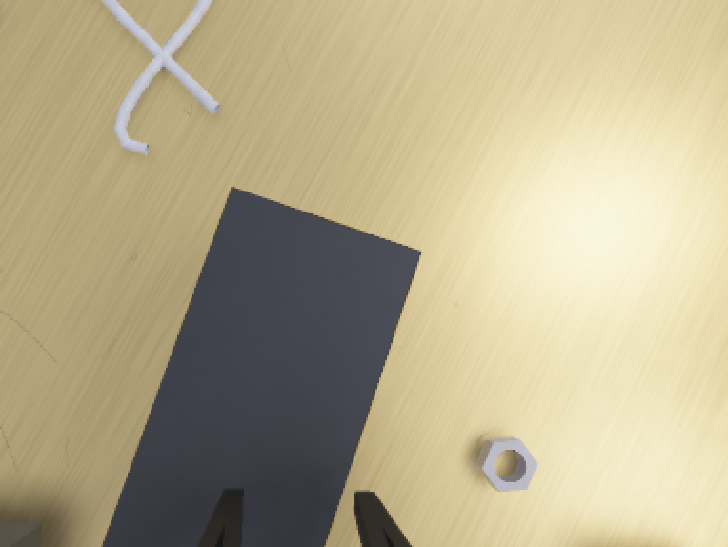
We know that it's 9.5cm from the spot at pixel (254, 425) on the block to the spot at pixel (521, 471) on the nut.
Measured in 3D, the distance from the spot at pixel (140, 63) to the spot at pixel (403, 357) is 12cm.
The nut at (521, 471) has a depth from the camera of 19cm.
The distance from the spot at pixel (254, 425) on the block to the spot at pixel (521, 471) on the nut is 9.5cm.
